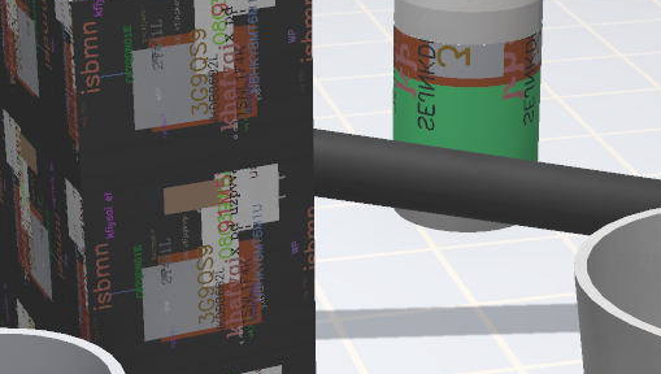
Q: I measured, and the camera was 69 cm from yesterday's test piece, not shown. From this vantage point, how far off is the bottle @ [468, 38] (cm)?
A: 72.2
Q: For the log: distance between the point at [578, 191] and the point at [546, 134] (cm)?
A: 20.1
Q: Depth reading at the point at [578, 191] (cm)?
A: 64.8
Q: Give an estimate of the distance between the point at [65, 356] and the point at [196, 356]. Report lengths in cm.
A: 5.5
